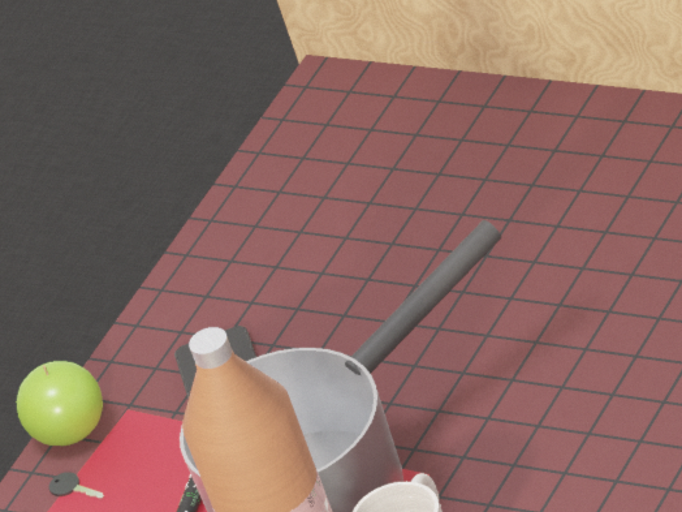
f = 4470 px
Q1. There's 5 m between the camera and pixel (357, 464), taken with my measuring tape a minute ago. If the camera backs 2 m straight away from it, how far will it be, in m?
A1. 7

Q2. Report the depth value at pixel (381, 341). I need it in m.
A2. 5.11

